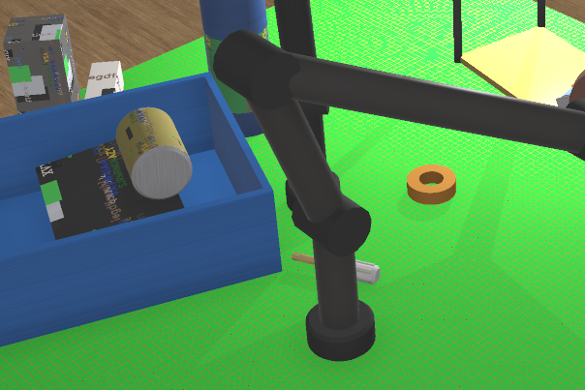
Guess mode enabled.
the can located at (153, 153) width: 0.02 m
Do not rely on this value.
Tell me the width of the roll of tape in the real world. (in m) 0.06
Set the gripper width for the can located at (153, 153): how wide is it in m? 0.07
